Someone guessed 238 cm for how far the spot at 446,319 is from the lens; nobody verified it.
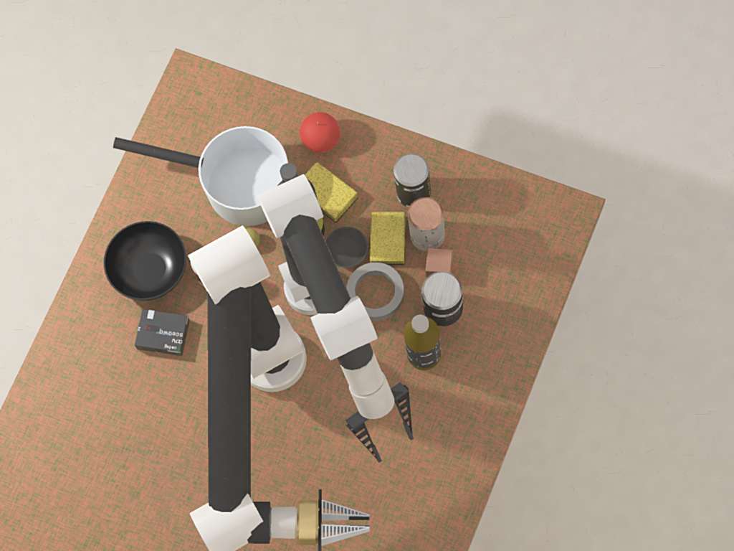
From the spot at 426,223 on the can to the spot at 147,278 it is 56 cm.
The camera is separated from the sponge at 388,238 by 332 cm.
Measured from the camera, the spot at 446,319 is 324 cm away.
